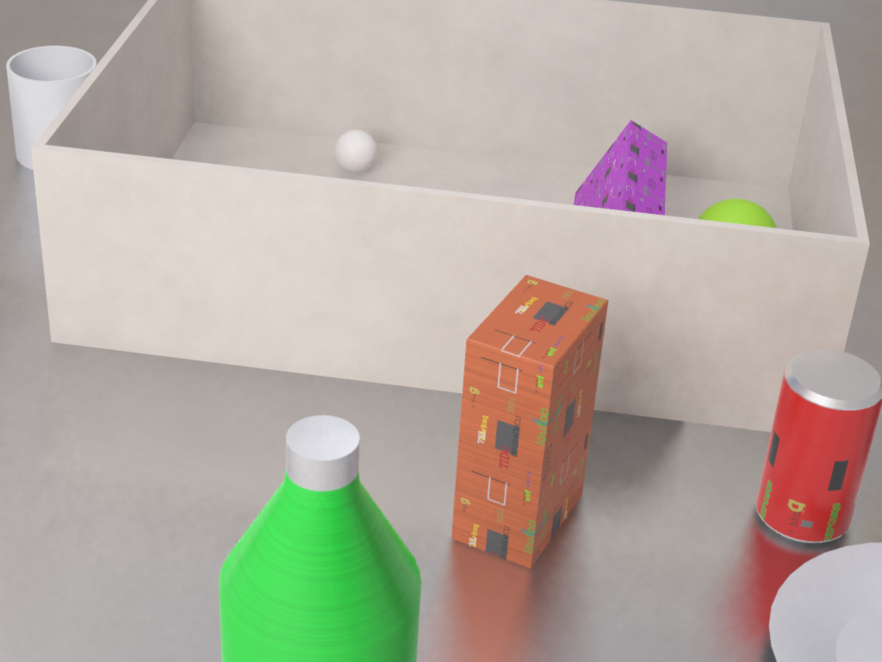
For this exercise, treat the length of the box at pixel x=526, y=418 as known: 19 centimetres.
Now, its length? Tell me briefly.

It's 19 centimetres long.

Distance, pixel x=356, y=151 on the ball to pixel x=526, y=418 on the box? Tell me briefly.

55.1 centimetres

